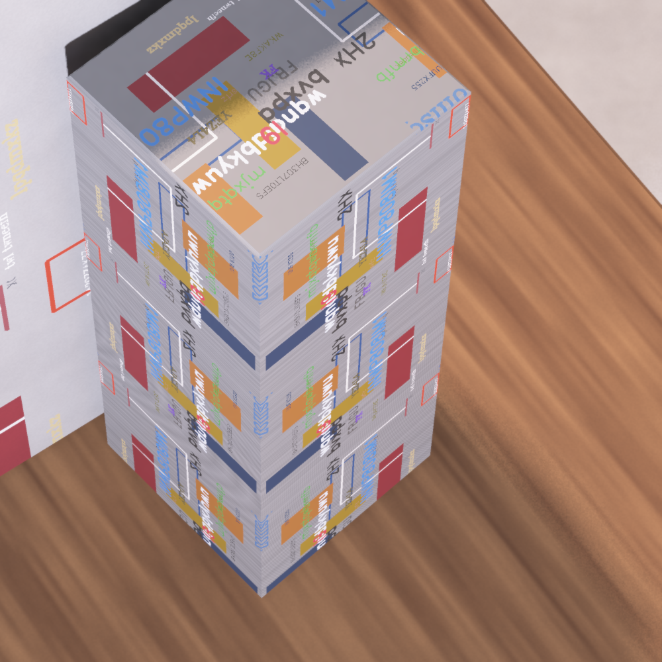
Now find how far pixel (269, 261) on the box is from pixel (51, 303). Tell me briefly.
Just about 143 millimetres.
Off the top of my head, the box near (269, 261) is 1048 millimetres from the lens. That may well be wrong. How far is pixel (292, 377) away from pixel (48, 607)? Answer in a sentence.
The distance is about 150 millimetres.
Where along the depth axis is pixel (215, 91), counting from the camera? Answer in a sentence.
It's 697 millimetres away.
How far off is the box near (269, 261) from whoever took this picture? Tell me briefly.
About 680 millimetres from the camera.
